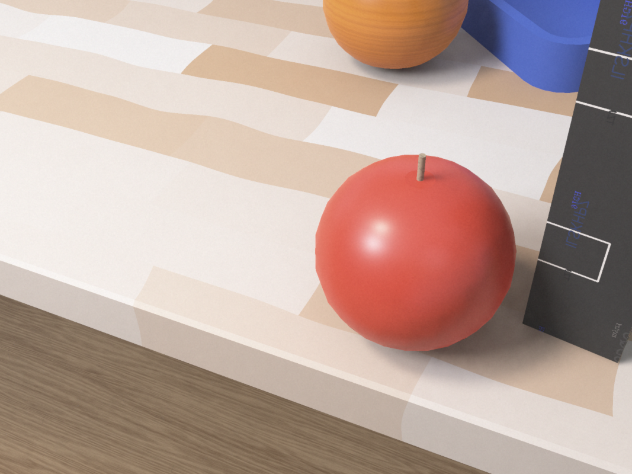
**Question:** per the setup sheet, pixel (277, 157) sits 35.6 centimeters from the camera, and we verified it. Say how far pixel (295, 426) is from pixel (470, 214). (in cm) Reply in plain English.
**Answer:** Taking depth into account, pixel (295, 426) and pixel (470, 214) are 90.5 centimeters apart.

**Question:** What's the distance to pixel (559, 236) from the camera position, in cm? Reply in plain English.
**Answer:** The scene depth at pixel (559, 236) is 24.6 centimeters.

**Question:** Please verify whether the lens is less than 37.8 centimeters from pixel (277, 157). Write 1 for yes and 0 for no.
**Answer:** 1

